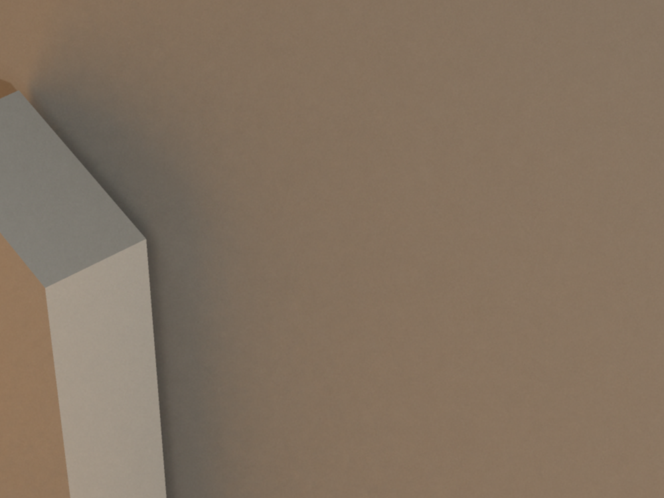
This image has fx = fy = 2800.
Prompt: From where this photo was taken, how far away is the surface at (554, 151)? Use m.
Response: Its depth is about 0.426 m.

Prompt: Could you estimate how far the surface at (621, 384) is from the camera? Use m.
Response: About 0.44 m.

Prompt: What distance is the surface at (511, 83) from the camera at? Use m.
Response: Around 0.428 m.

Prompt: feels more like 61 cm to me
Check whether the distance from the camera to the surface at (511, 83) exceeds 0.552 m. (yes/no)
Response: No

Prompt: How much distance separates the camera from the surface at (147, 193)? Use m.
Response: It's roughly 0.59 m from the lens.

